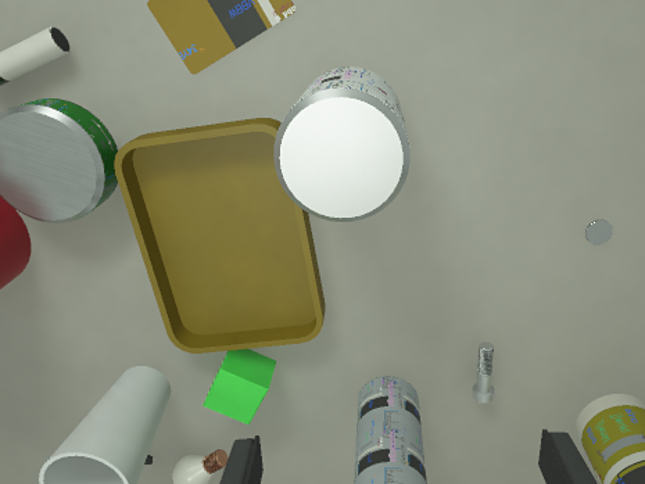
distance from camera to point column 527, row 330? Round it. Approx. 0.46 meters
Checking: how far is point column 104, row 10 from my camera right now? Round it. Approx. 0.39 meters
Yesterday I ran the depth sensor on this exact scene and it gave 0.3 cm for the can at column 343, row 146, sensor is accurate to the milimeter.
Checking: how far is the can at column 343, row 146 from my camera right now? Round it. About 0.3 meters, going by the photo. Is 0.3 cm a typo?
